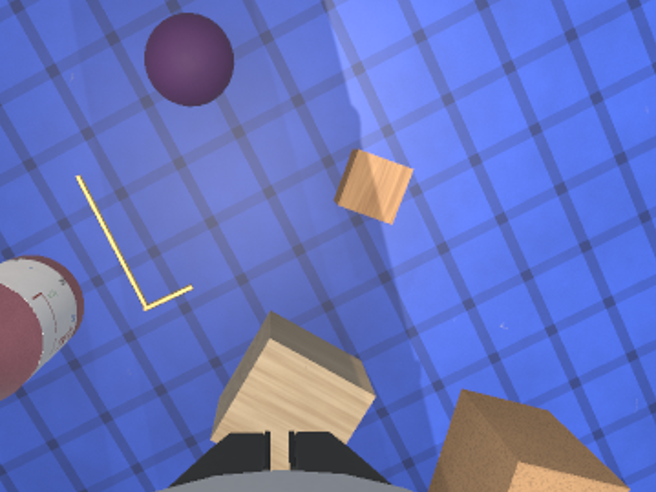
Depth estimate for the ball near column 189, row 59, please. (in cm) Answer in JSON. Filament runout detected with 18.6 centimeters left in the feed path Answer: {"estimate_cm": 32.4}
